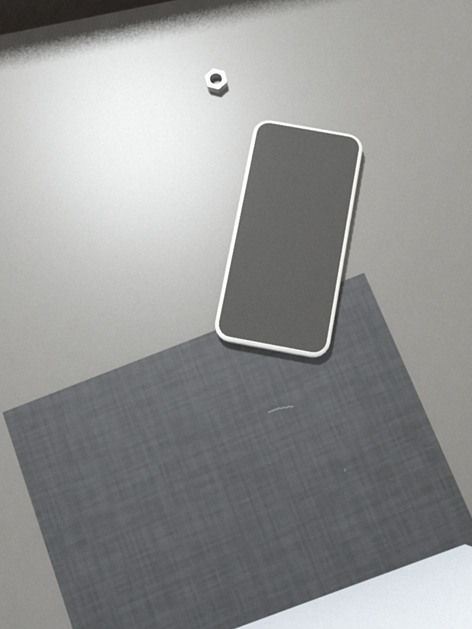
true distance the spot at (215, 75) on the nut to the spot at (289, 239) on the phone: 12.5 centimeters
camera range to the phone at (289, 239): 46.8 centimeters
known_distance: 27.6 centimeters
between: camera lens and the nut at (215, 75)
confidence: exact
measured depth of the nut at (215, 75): 27.6 centimeters
